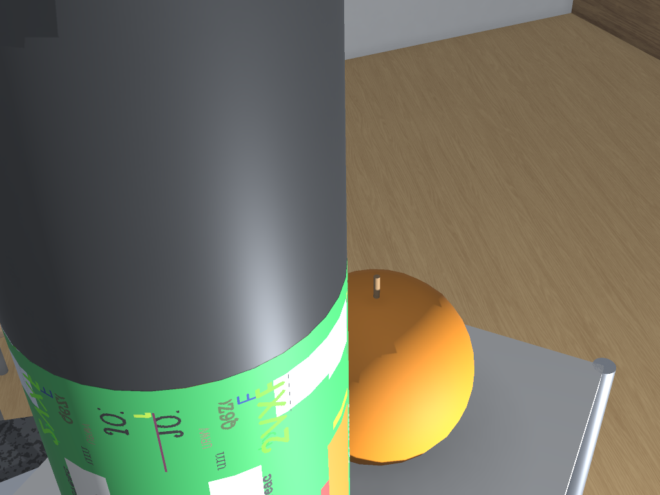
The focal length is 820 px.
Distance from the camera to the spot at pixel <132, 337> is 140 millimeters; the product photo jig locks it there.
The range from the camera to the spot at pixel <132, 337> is 140 millimeters.
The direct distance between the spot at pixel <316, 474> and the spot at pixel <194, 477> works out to 33 millimeters.
